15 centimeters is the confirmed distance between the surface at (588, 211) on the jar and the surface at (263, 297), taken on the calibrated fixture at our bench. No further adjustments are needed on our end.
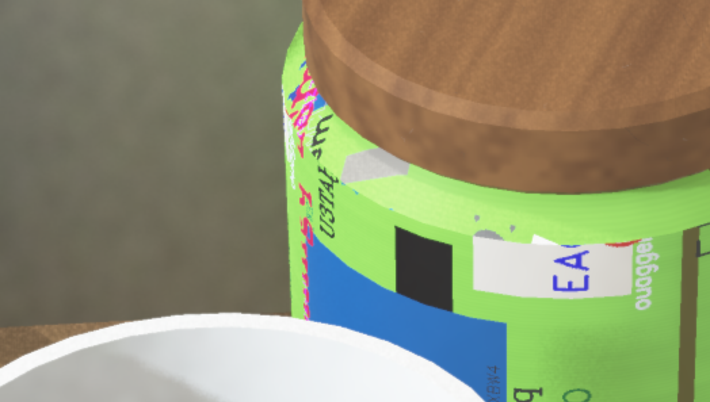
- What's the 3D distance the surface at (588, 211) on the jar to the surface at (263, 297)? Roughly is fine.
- 15 centimeters
